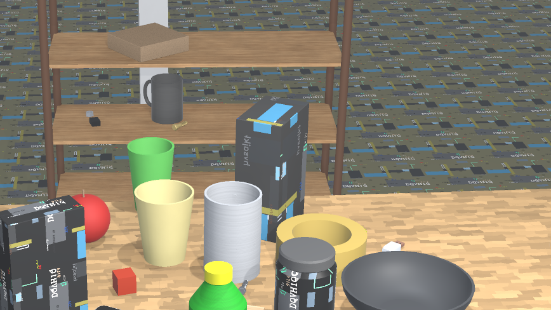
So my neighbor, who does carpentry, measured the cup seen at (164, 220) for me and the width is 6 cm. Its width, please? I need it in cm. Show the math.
Real size: about 6.0 cm (given)
Answer: 6.0 cm
